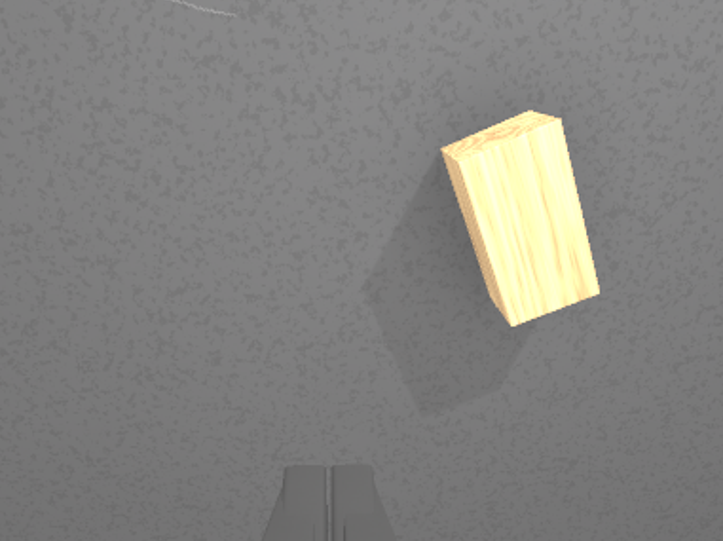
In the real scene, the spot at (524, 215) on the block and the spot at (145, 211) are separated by 16 cm, point to point.
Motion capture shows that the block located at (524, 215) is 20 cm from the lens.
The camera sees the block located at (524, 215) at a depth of 20 cm.
